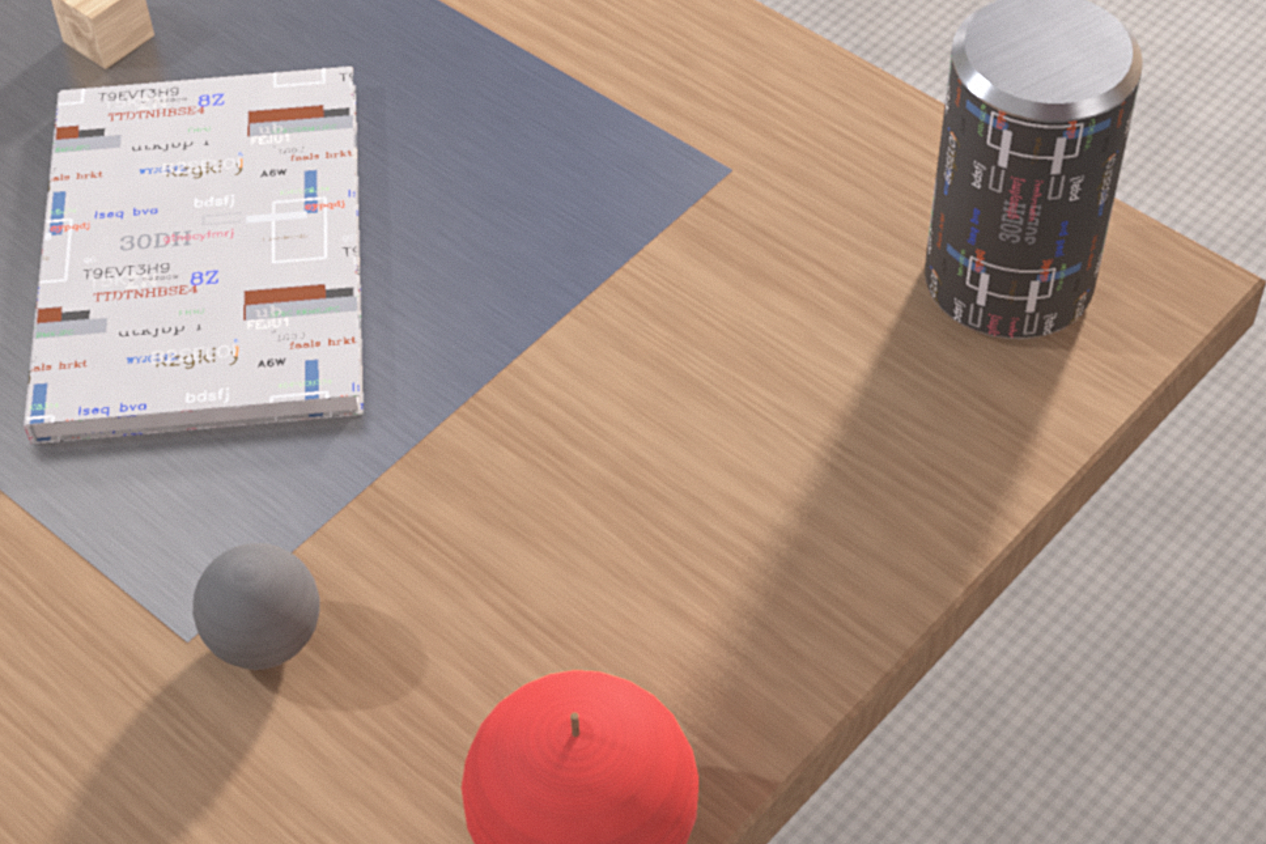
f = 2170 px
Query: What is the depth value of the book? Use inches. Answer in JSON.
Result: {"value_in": 34}
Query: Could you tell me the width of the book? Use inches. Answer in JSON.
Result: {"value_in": 5}
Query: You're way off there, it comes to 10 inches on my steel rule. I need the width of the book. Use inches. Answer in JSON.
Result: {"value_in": 10}
